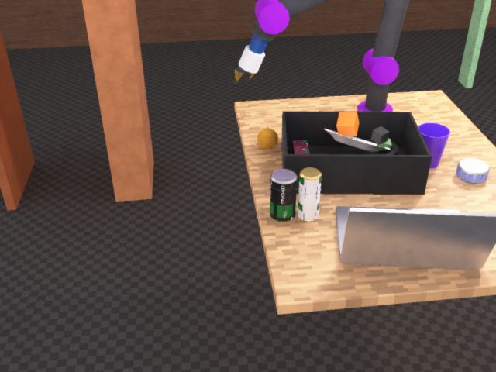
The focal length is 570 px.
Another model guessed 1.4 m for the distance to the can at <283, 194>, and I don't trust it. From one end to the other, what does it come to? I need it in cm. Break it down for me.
Depth ~ 141.9 cm
Endpoints: (283, 169), (283, 221)
Apparent size = 221 - 169 = 52 px
Real size = depth * apparent size / focal length = 141.9 * 52 / 570 = 12.9 cm
